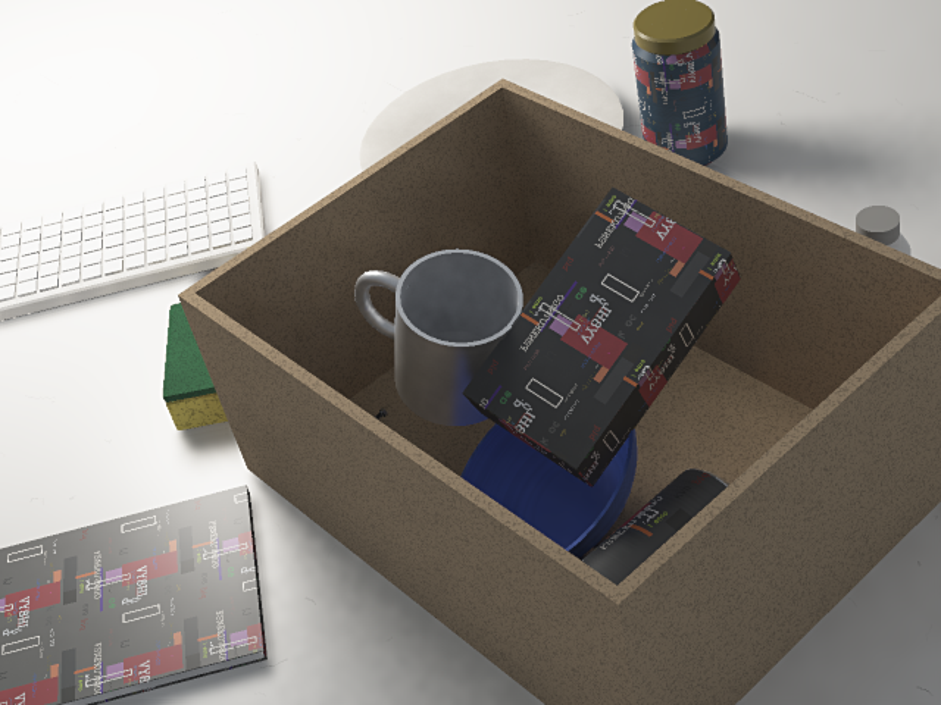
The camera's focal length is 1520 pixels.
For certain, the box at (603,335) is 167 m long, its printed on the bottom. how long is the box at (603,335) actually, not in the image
I think there's been a mix-up: it looks like 167 millimeters, not 167 m.

